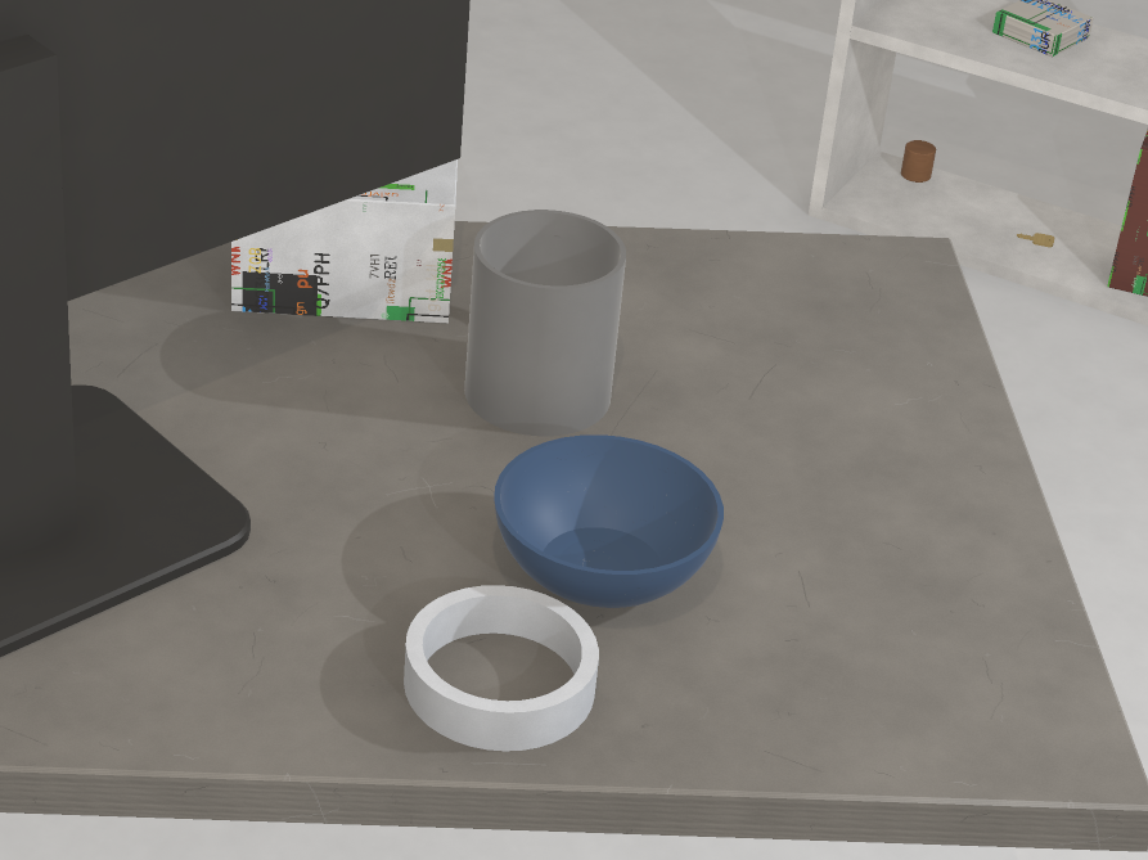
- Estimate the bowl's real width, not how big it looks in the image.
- Roughly 4.4 inches.
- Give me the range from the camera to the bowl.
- Roughly 49.3 inches.
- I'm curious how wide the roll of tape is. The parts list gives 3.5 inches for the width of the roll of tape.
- 3.5 inches.
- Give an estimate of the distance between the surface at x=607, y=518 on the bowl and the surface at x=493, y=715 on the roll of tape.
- Roughly 7.1 inches.
